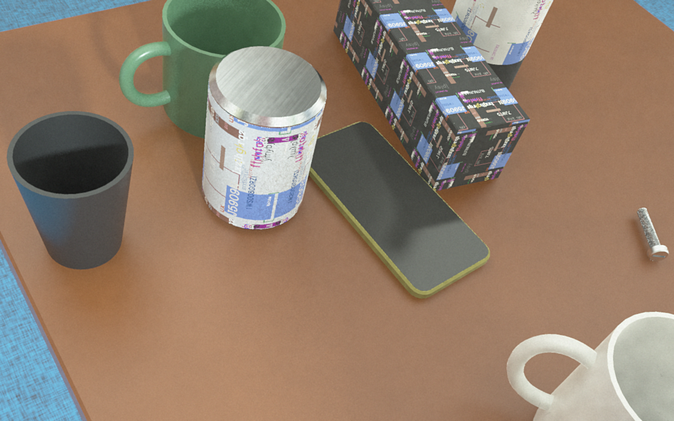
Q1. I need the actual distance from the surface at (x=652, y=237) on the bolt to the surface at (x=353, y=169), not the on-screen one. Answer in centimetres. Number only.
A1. 24.3

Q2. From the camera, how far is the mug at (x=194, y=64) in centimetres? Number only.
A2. 49.5

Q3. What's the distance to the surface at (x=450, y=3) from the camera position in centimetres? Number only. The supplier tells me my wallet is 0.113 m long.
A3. 73.3

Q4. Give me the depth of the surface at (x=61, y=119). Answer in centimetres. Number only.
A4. 42.4

